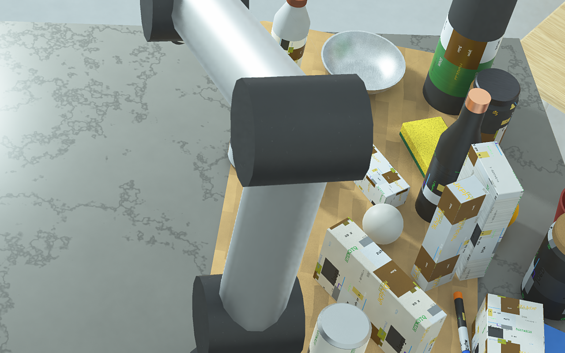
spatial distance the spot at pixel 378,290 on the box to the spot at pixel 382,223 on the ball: 14.9 centimetres
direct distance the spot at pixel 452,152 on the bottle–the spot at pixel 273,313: 44 centimetres
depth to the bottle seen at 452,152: 160.8 centimetres
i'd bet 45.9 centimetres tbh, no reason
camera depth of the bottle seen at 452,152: 160.8 centimetres
